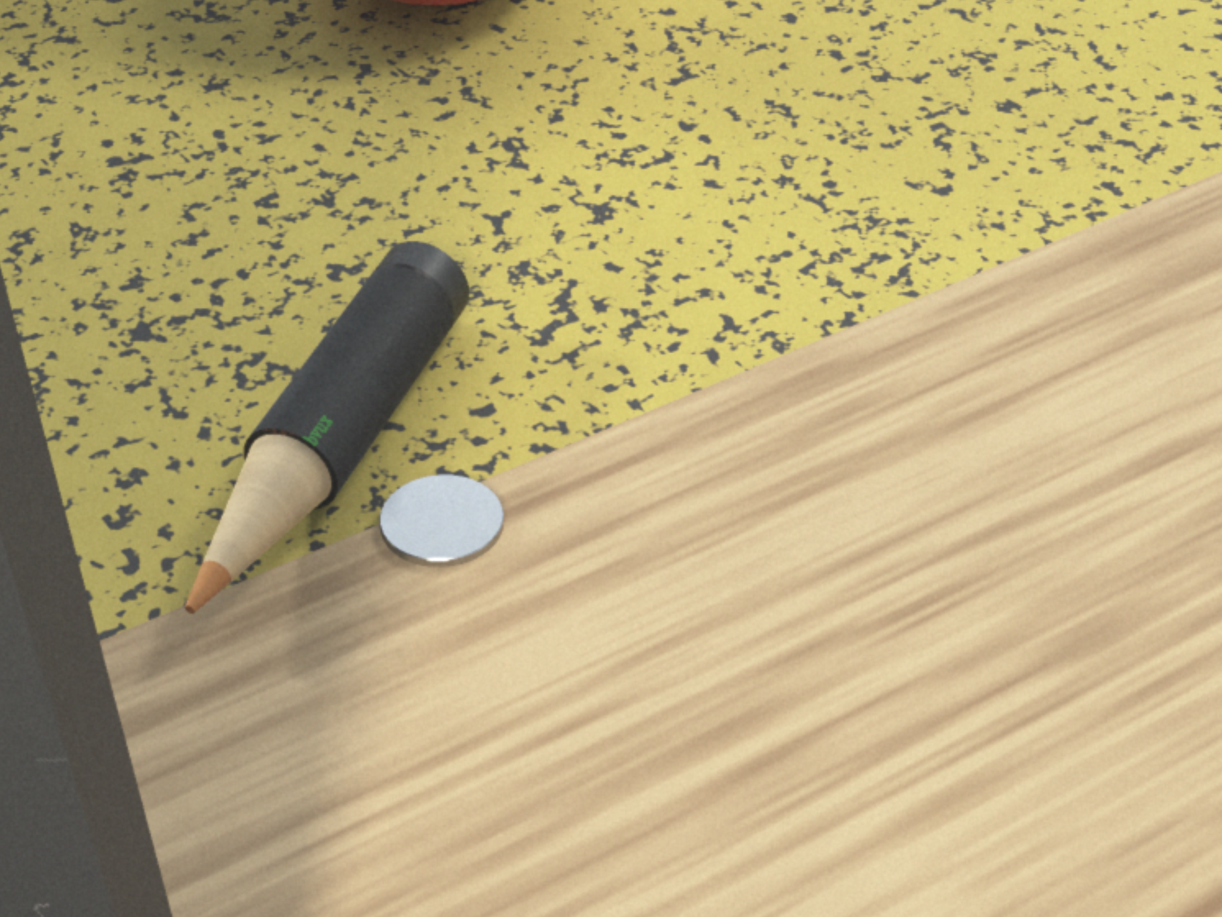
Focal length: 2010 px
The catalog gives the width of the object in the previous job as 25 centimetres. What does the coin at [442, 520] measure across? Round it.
2 centimetres.

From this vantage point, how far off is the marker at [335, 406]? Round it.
35 centimetres.

